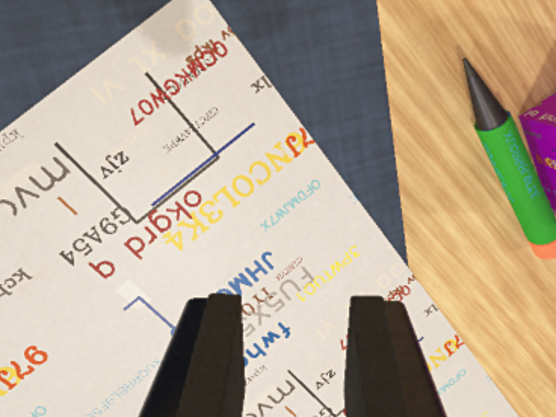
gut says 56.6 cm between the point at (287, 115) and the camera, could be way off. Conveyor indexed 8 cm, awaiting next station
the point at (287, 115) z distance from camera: 19.2 cm
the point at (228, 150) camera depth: 19.1 cm
